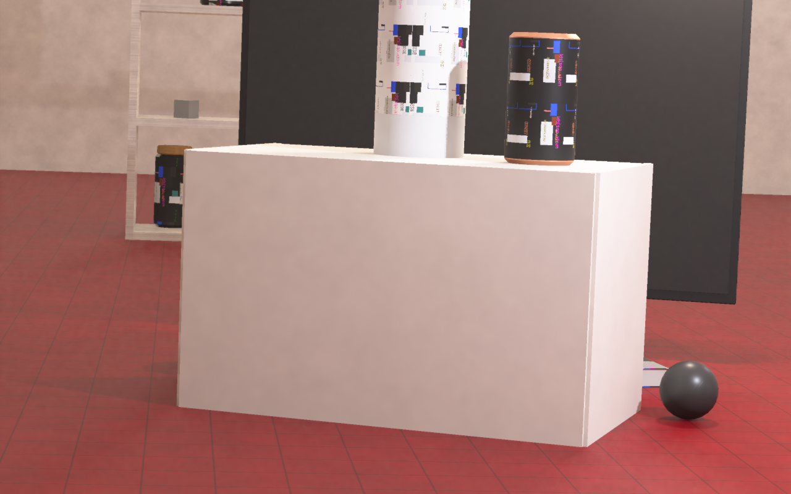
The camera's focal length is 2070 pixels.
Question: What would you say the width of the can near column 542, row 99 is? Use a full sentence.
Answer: The can near column 542, row 99 measures 0.06 meters across.

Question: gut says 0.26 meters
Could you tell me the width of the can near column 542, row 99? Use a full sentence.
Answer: The width across the can near column 542, row 99 works out to 0.06 meters.

